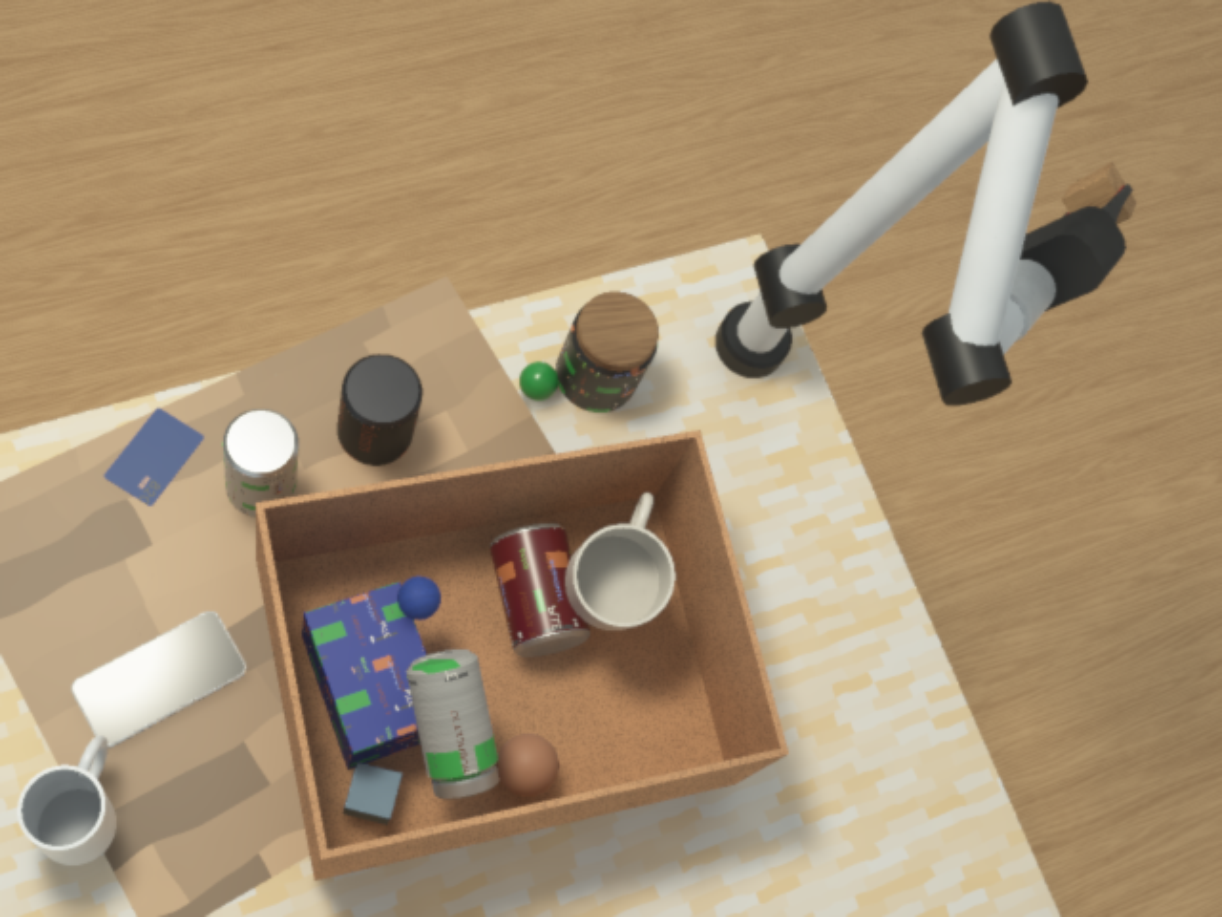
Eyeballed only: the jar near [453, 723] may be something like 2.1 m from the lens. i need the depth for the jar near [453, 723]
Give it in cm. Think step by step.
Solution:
Real size ≈ 6.1 cm
Endpoints: (418, 731), (489, 717)
Size in the image = √((489 − 418)² + (731 − 717)²) = 72 px
Focal length ≈ 1610 px
Depth = focal length × real size ÷ size in the image = 1610 × 6.1 ÷ 72 = 136.4 cm
